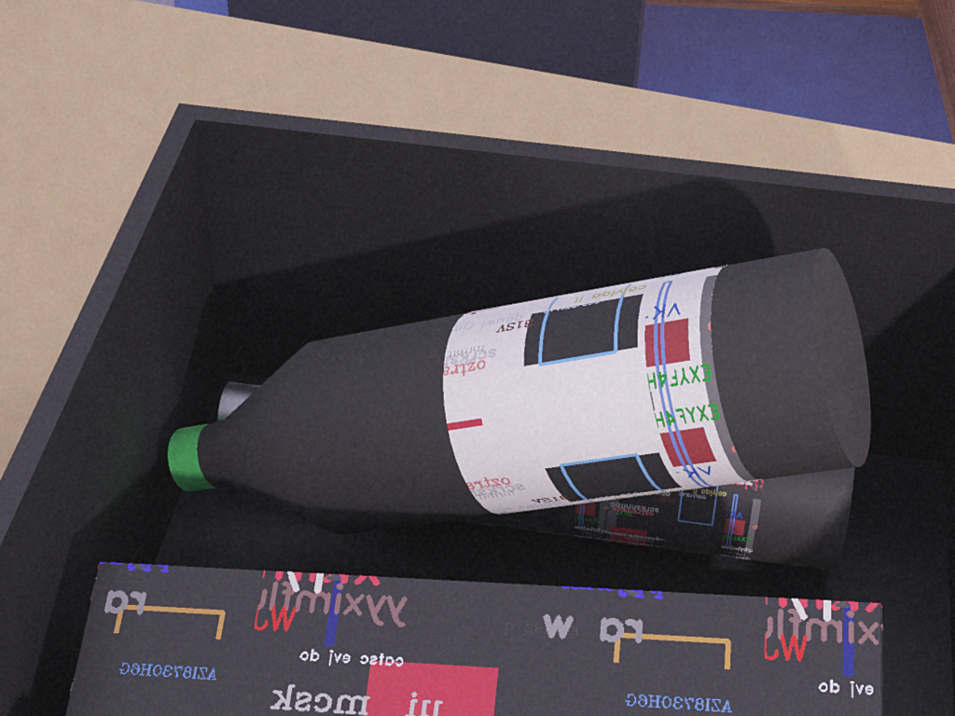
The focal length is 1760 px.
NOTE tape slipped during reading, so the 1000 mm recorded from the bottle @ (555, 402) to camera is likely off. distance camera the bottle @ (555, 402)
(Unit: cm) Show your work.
Real size ≈ 8.6 cm
Endpoints: (498, 307), (534, 509)
Size in pixels = √((534 - 498)² + (509 - 307)²) = 205 px
Depth = focal length · real size / size in pixels = 1760 · 8.6 / 205 = 73.8 cm
